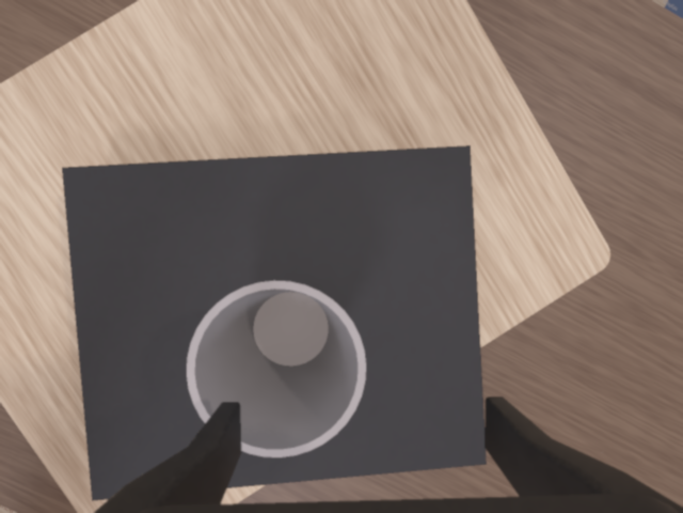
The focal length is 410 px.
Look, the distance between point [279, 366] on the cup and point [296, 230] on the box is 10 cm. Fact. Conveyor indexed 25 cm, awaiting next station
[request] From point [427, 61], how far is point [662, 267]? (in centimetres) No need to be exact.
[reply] From point [427, 61] to point [662, 267] it is 29 cm.
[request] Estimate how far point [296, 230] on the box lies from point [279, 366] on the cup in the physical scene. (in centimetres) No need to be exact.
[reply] Measured in 3D, the distance from point [279, 366] on the cup to point [296, 230] on the box is 10 cm.
